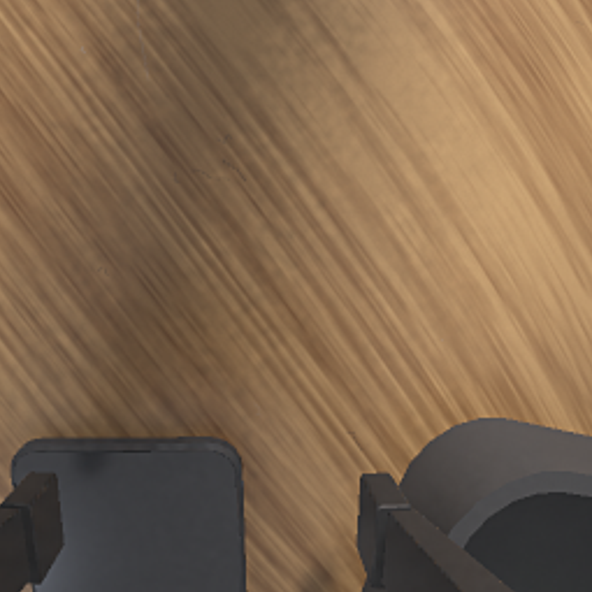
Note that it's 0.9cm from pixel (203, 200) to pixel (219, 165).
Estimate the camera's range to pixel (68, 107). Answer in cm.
13.8
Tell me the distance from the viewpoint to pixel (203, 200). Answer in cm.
14.4
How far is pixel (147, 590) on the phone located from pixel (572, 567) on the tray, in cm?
12.4
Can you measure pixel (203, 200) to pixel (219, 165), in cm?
0.9
